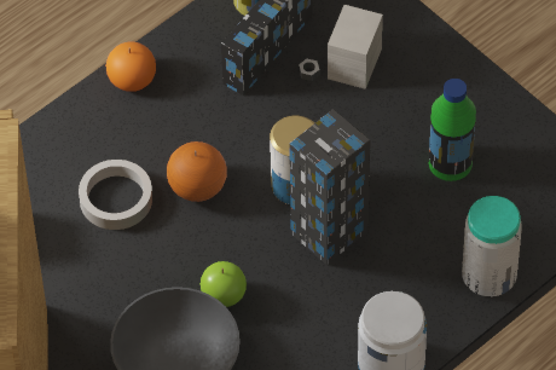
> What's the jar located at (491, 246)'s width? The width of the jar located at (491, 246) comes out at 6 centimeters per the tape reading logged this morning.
6 centimeters
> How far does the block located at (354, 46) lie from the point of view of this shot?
336 centimeters
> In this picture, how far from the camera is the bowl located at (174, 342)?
321 centimeters
